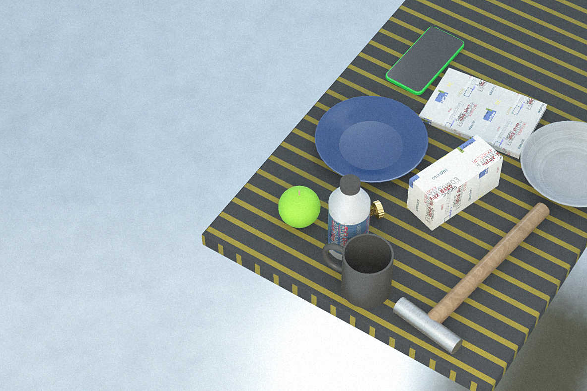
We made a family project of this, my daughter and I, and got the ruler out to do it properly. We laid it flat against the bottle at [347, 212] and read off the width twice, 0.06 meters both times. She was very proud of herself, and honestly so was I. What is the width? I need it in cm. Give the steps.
Real size = 6.0 cm (from the question)
No estimate is needed, so the answer is 6.0 cm.
